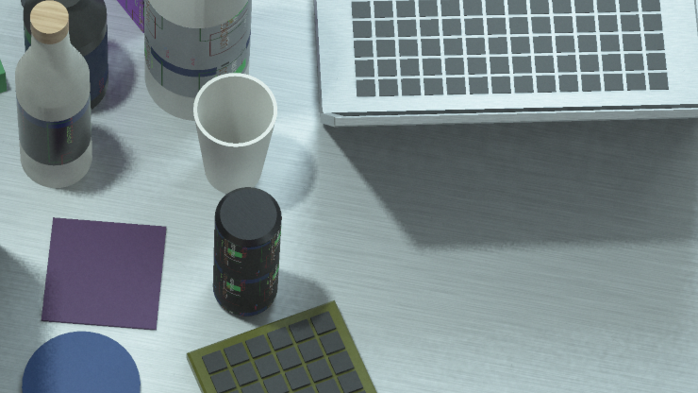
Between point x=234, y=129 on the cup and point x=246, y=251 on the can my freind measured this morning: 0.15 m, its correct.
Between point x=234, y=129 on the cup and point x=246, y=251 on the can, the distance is 0.15 m.
